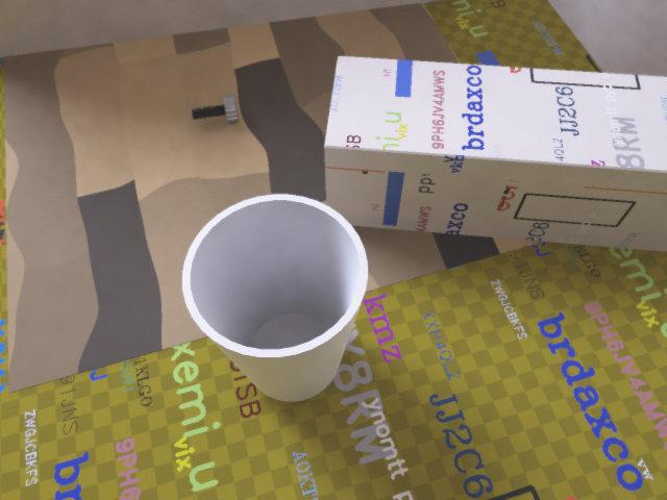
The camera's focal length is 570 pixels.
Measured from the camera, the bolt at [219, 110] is 38 cm away.
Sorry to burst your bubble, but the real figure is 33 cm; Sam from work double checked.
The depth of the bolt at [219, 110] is 33 cm.
